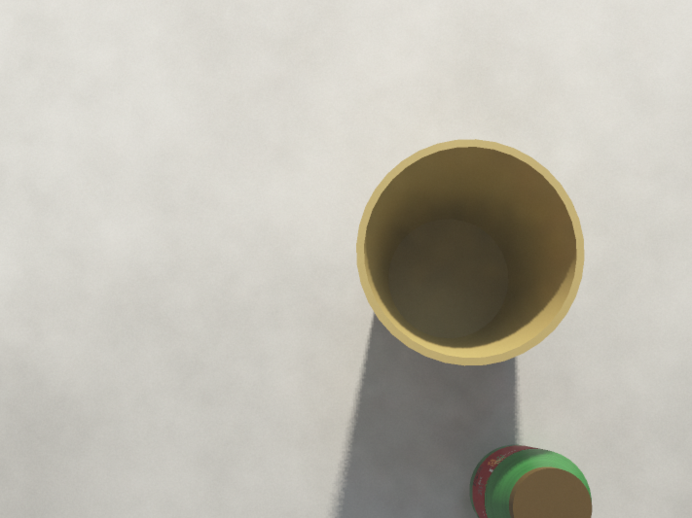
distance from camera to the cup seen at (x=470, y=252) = 65.1 centimeters
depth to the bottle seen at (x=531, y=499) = 53 centimeters
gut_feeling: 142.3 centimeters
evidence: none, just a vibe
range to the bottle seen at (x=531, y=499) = 53 centimeters
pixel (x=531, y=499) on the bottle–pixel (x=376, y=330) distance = 14.5 centimeters
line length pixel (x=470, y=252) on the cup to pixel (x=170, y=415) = 15.8 centimeters
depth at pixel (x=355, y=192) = 65.8 centimeters
